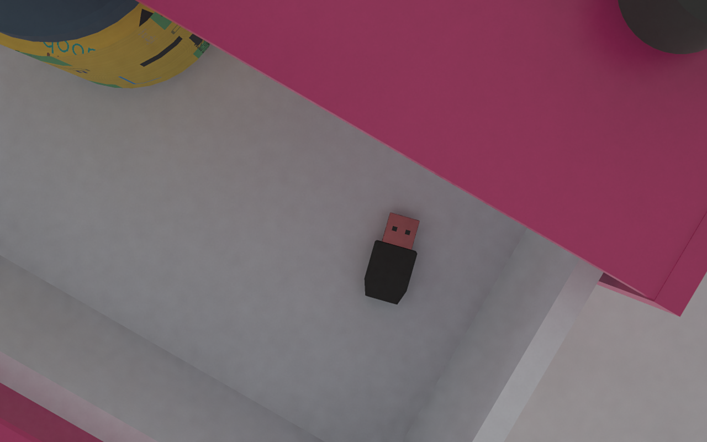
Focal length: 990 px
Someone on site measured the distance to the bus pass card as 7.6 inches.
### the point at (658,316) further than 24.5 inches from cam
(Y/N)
Y

